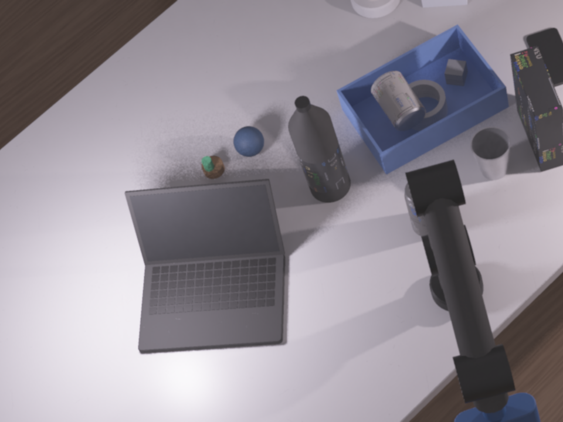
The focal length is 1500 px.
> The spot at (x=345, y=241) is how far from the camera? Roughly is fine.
10 feet
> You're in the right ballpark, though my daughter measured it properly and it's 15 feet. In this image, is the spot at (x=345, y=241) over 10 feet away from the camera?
yes
